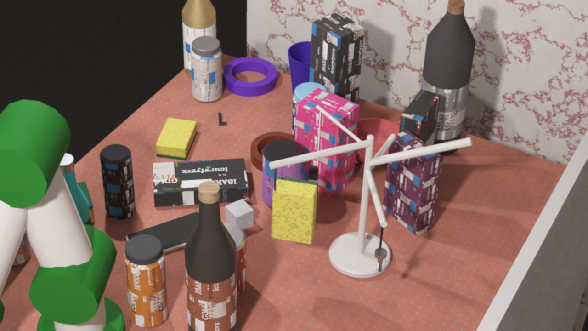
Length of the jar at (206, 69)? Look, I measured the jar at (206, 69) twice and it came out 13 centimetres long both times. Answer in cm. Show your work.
True size ≈ 13.0 cm (from the question)
So the length is 13.0 cm.
